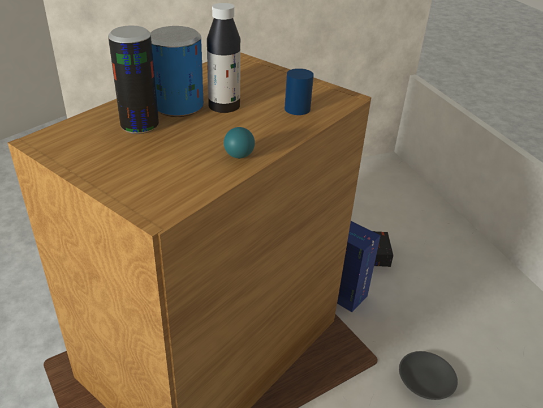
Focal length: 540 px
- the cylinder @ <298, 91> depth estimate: 77.8 centimetres
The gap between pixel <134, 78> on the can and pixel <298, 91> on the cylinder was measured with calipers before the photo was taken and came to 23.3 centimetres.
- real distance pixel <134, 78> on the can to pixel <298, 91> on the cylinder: 23.3 centimetres
